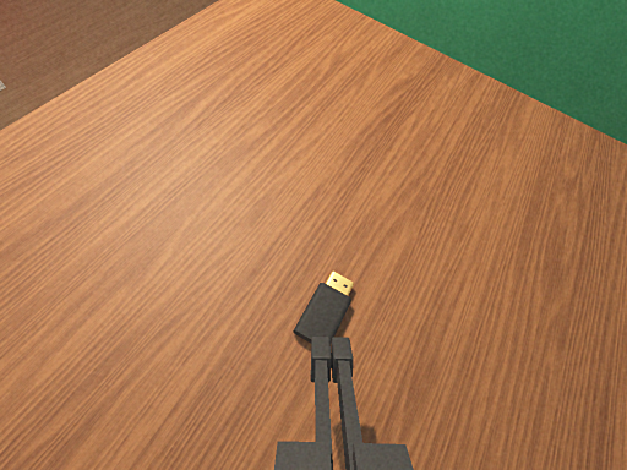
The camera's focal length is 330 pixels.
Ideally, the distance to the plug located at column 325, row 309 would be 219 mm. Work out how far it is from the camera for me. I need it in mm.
About 193 mm
